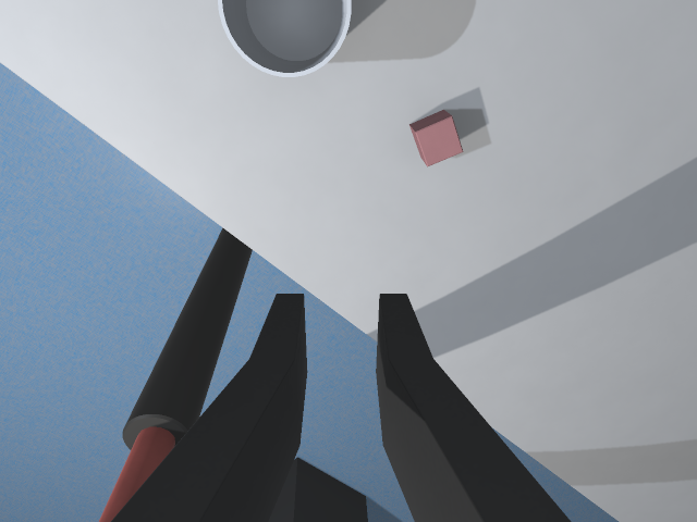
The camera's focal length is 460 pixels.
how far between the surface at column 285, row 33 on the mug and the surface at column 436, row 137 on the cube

Roughly 165 mm.

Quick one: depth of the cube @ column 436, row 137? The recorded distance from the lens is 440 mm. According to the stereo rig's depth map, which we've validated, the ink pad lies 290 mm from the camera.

440 mm.

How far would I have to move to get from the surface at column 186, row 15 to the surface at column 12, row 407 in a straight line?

Roughly 1648 mm.

